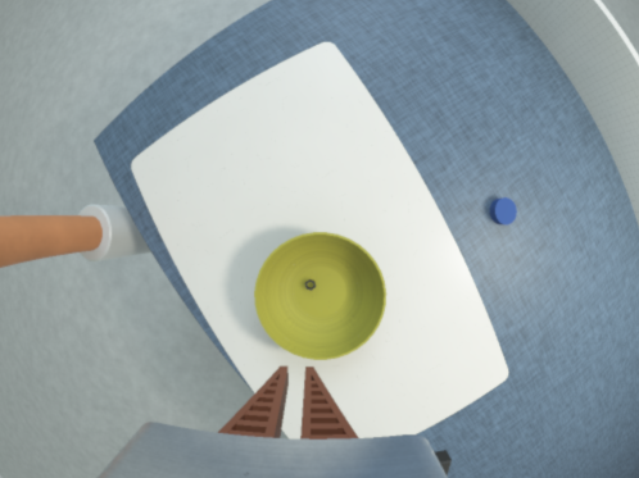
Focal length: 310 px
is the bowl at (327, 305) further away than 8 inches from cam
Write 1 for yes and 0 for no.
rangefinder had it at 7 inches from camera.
0
